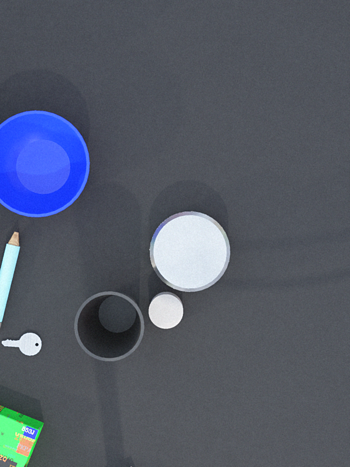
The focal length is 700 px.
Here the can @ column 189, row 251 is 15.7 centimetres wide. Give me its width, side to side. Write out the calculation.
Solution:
Physical span = 15.7 cm (from the question)
No estimate is needed, so the answer is 15.7 cm.
